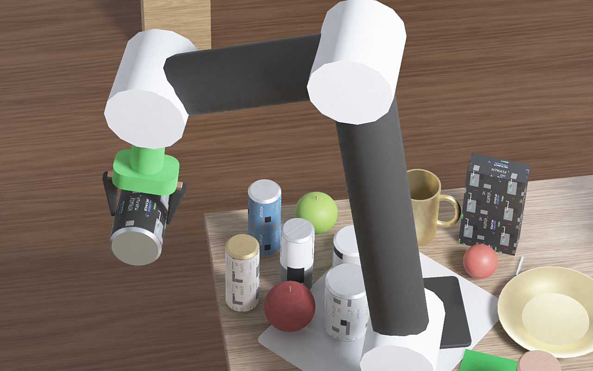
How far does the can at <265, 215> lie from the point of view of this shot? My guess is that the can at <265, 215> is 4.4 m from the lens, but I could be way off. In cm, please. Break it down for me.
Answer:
Actual span ≈ 5.2 cm
Edge pixels: (248, 217), (280, 217)
Span in the image = 280 − 248 = 32 px
Focal length ≈ 2020 px
Distance = focal length × actual span / span in the image = 2020 × 5.2 / 32 = 328.2 cm
